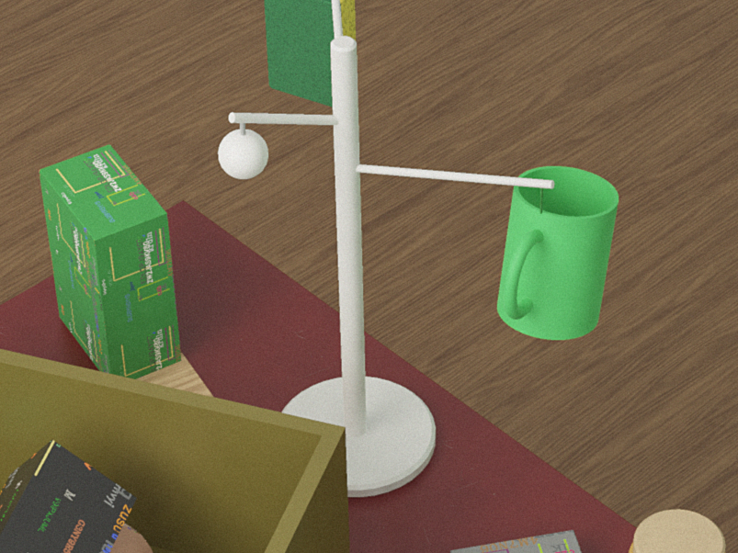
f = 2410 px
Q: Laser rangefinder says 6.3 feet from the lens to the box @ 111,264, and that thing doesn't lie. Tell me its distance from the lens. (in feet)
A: 6.3
